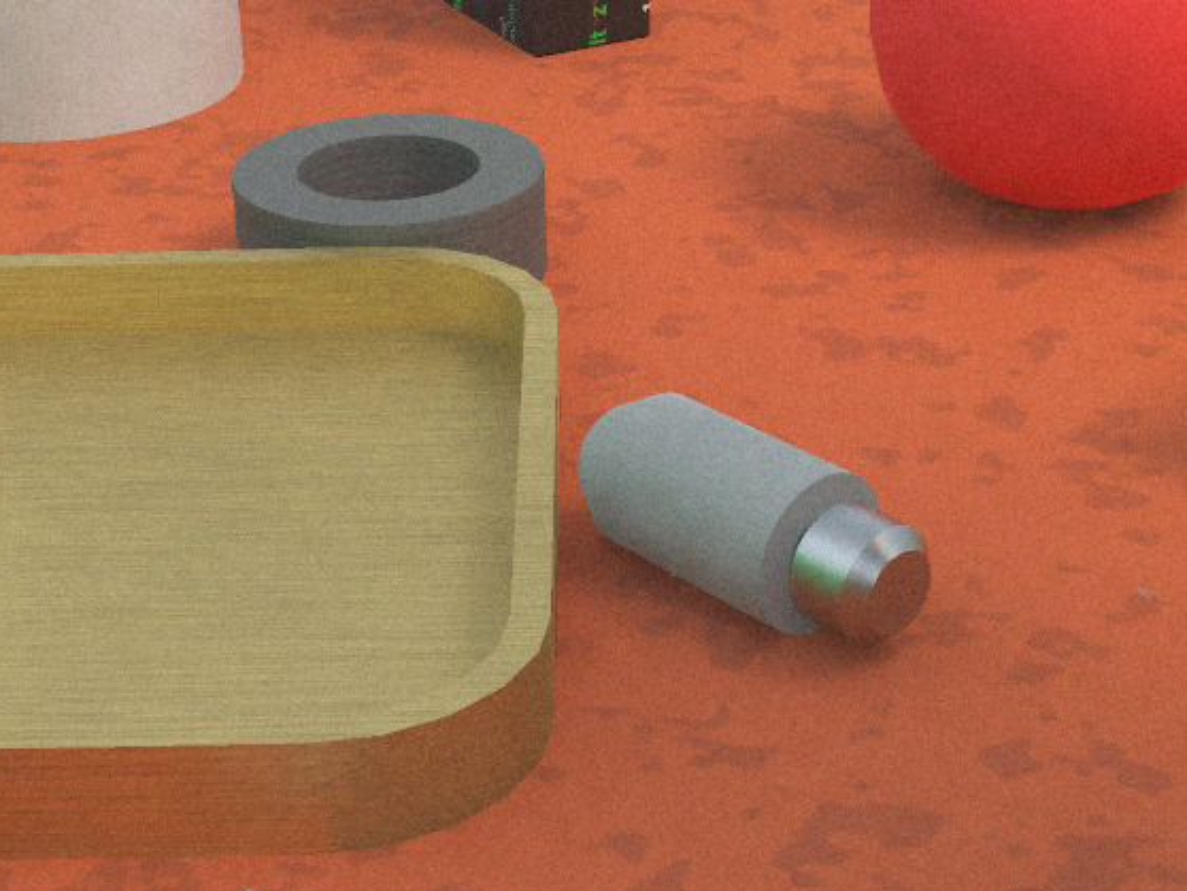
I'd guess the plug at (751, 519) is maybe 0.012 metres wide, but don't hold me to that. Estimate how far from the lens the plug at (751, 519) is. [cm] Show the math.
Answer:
Physical size ≈ 2.2 cm
Opposite edges: (717, 596), (792, 446)
Size in the image = sqrt((792 - 717)^2 + (596 - 446)^2) = 168 px
Focal length ≈ 2620 px
Distance from the camera = focal length * physical size / size in the image = 2620 * 2.2 / 168 = 34.3 cm
